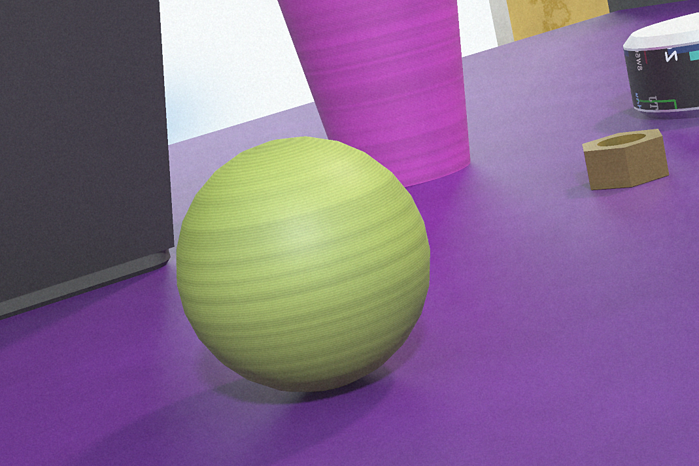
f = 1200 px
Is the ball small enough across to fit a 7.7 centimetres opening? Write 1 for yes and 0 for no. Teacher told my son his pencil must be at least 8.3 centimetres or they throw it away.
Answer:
1
